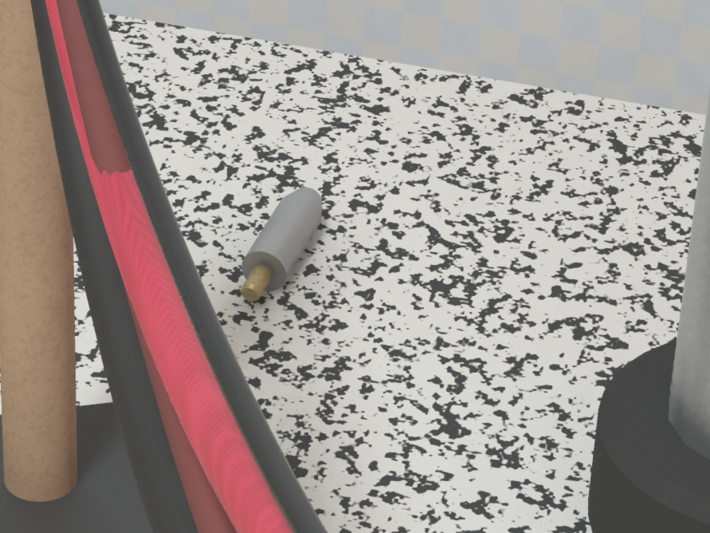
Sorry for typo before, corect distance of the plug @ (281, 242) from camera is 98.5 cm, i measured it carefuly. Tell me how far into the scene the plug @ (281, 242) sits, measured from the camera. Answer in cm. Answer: 98.5 cm
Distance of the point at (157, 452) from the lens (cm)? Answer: 62.1 cm
